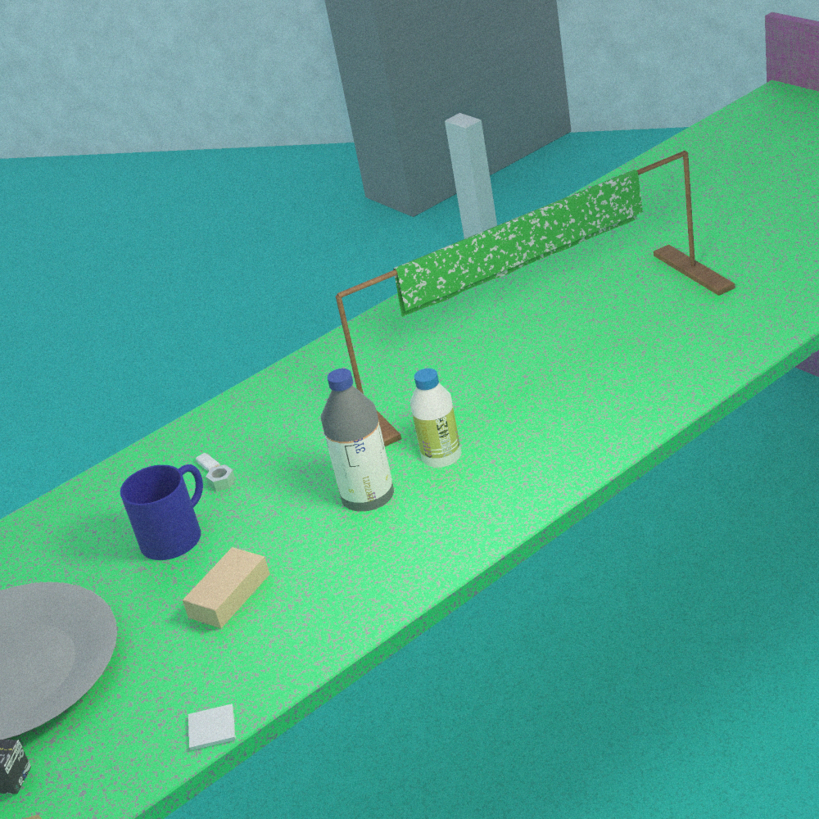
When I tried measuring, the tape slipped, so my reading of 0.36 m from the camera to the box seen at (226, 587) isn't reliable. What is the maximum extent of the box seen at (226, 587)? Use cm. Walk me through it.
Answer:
Distance from the camera ≈ 171.2 cm
Edges: (196, 620), (255, 554)
Size in pixels = √((255 - 196)² + (620 - 554)²) = 89 px
Focal length ≈ 1430 px
True size = distance from the camera × size in pixels / focal length = 171.2 × 89 / 1430 = 10.7 cm
